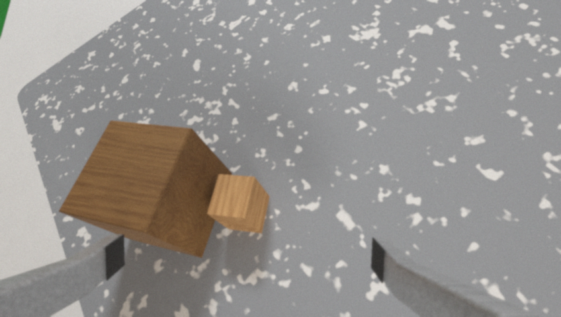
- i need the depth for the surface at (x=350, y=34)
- Close to 10.7 inches.
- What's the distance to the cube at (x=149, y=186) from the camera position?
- Approximately 6.7 inches.
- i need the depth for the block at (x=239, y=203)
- It's 7.3 inches away.
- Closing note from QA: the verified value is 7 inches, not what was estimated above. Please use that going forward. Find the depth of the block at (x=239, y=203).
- According to the information above, 7 inches.
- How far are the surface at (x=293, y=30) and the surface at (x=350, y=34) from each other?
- 2 inches
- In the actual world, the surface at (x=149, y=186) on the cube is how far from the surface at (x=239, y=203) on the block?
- I get 1.9 inches.
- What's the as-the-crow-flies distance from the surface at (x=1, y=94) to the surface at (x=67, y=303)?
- 14.6 inches
